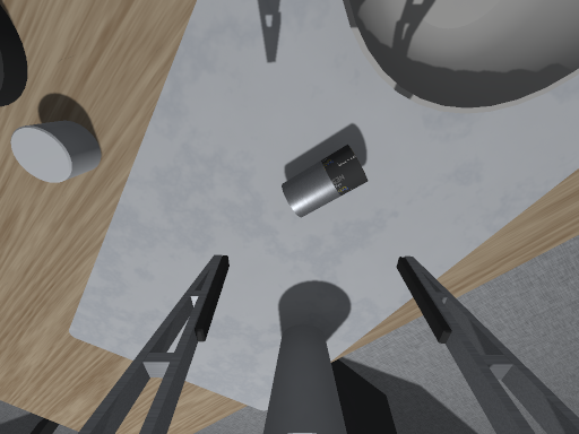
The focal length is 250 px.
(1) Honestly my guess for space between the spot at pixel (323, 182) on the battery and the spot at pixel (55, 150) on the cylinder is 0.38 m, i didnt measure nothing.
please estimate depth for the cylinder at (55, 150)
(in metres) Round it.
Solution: About 0.18 m.
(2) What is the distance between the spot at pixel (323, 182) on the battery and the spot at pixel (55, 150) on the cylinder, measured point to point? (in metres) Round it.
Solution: About 0.2 m.
